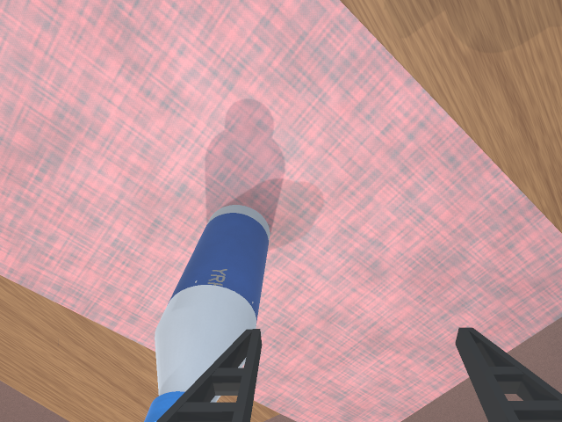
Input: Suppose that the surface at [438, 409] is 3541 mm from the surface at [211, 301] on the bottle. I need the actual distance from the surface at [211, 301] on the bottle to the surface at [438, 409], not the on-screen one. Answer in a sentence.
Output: It comes to 3541 mm.
